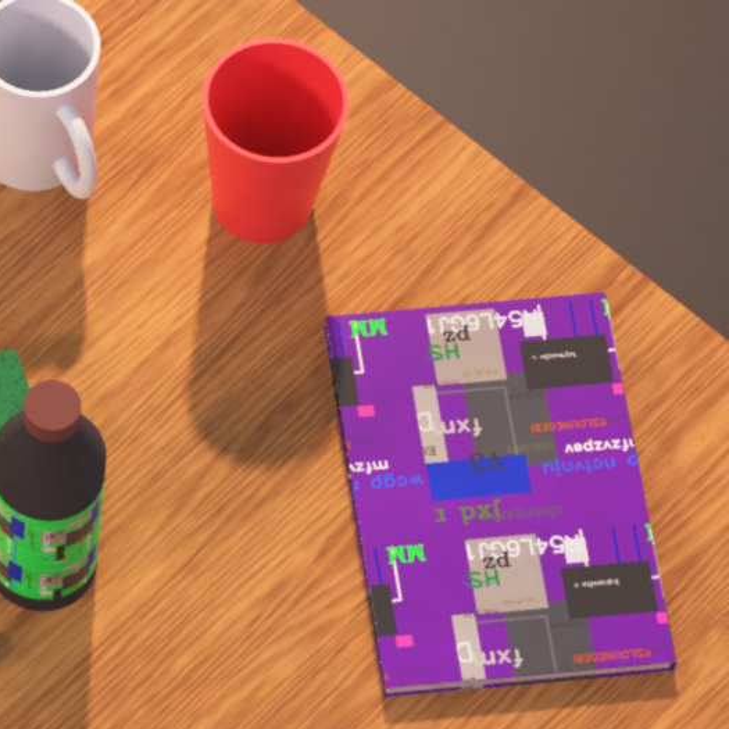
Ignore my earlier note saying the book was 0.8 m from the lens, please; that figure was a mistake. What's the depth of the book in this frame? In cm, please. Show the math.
True span: about 16.2 cm
Opposite edges: (354, 517), (639, 471)
Span in the image = sqrt((639 - 354)^2 + (517 - 471)^2) = 289 px
Focal length: about 5130 px
Depth = focal length * true span / span in the image = 5130 * 16.2 / 289 = 287.6 cm
